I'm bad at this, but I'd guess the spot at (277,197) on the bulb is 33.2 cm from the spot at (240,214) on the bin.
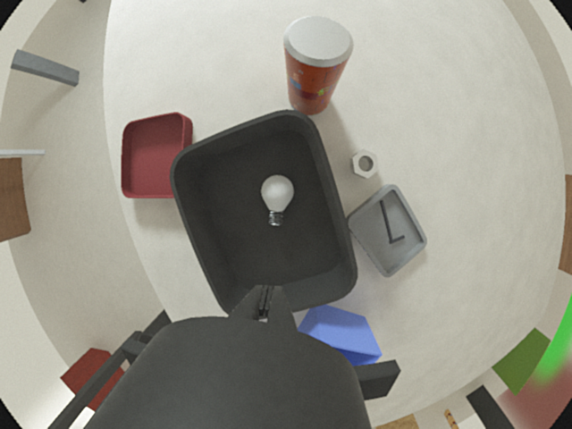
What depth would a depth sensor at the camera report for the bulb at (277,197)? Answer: around 22.9 cm
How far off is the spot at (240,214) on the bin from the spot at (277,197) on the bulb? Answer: around 6.8 cm
